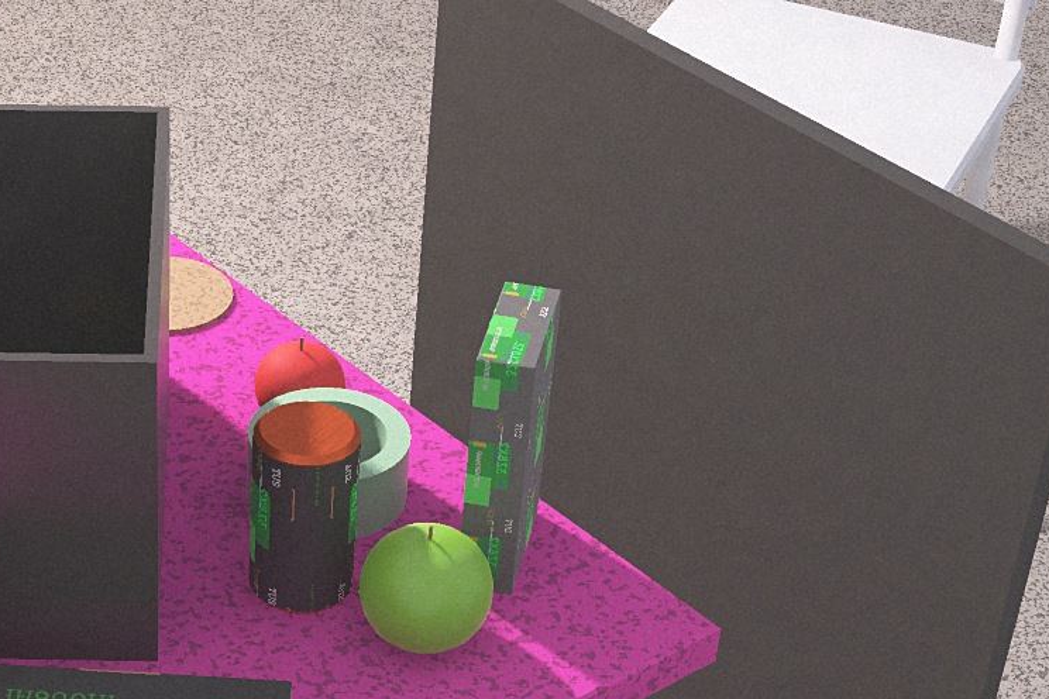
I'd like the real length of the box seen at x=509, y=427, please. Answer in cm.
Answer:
18 cm.
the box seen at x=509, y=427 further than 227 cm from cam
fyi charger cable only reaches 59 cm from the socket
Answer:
No.
